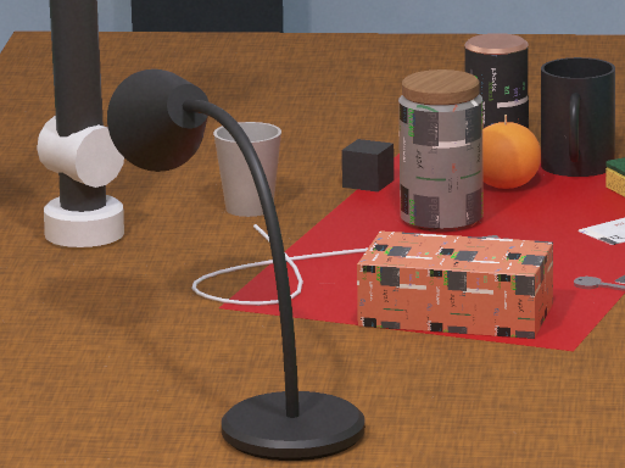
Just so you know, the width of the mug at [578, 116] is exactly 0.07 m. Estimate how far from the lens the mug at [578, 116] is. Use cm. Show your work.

True span = 7.0 cm (given)
Opposite edges: (541, 116), (614, 116)
Span in the image = 614 - 541 = 73 px
Focal length: about 3600 px
Depth = focal length * true span / span in the image = 3600 * 7.0 / 73 = 345.2 cm
